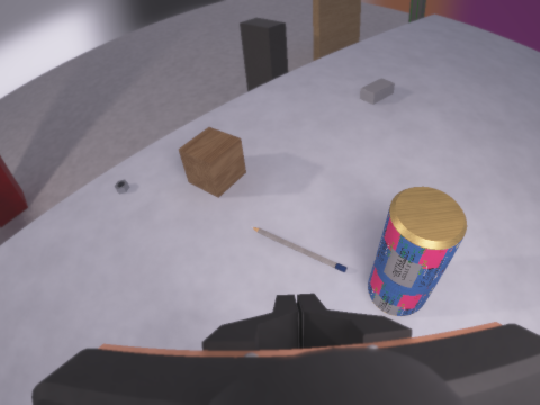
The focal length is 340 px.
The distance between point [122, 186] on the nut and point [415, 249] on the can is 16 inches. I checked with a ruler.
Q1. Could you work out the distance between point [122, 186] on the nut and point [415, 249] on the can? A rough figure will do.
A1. It comes to 16 inches.

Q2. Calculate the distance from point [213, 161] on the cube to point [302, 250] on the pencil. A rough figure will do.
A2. Straight line: 6 inches.

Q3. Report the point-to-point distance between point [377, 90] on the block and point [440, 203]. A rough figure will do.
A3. It comes to 15 inches.

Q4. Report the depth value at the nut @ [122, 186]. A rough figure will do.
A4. Depth: 18 inches.

